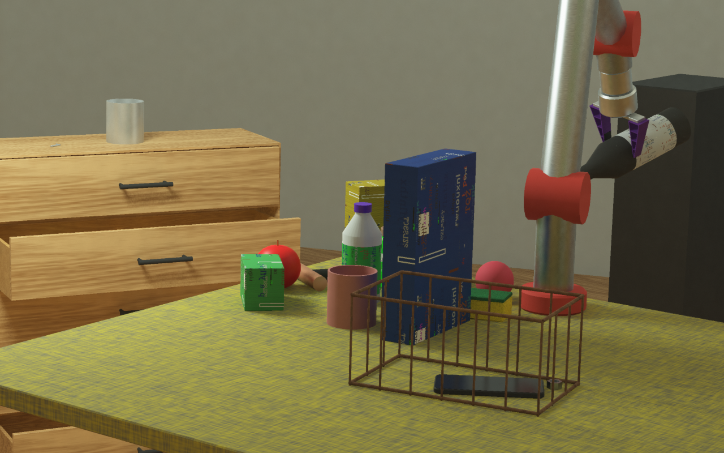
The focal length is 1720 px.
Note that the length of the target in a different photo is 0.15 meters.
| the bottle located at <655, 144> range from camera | 3.36 meters |
